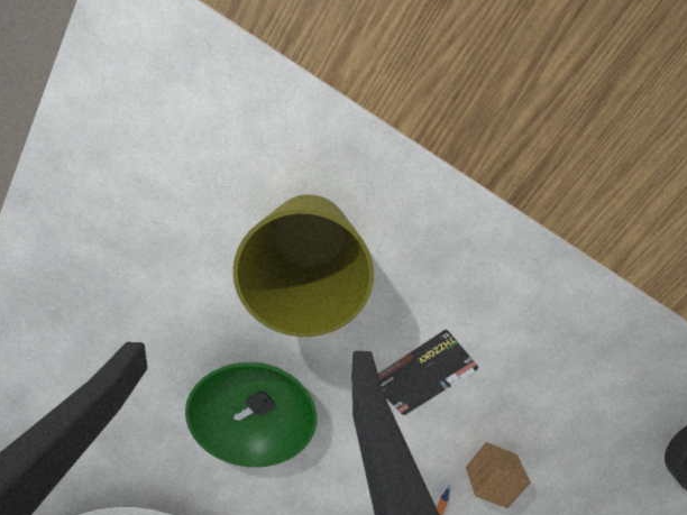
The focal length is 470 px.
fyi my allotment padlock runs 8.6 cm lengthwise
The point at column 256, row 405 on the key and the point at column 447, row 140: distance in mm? 816
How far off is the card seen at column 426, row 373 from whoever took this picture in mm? 428
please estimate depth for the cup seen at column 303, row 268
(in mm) 379
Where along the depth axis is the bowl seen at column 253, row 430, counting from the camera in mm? 441
